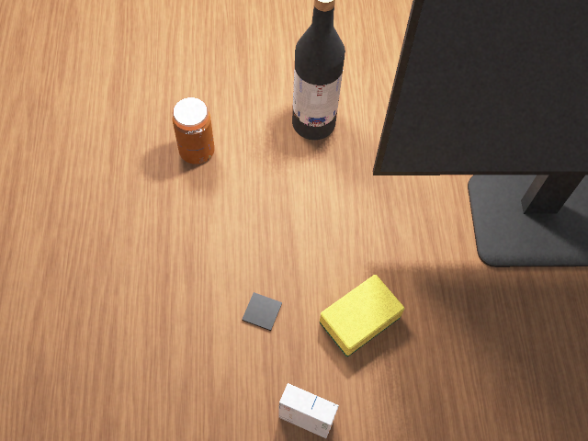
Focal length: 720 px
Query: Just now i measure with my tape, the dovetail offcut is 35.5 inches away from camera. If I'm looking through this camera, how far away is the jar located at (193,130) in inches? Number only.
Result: 44.4
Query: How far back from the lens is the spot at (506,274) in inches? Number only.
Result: 44.7
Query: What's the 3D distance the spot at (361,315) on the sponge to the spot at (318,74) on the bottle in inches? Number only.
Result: 14.3
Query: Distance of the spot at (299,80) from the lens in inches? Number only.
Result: 44.2
